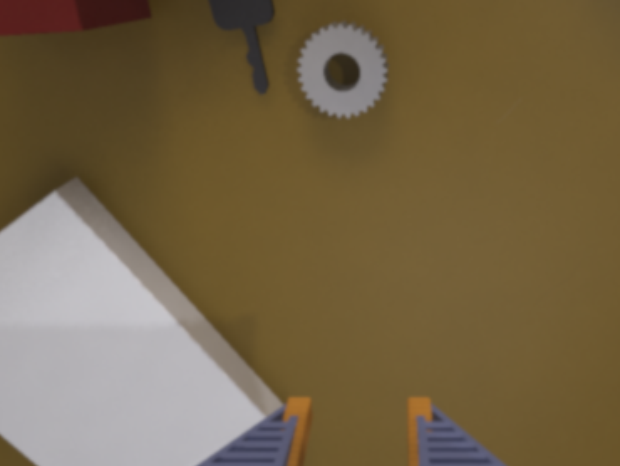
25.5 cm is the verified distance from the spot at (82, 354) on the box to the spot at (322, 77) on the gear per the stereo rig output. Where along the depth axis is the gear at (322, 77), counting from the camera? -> 33.9 cm.
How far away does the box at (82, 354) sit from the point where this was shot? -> 43.4 cm.
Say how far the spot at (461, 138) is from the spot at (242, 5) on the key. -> 14.6 cm.
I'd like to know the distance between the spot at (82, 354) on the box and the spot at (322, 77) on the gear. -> 25.5 cm.
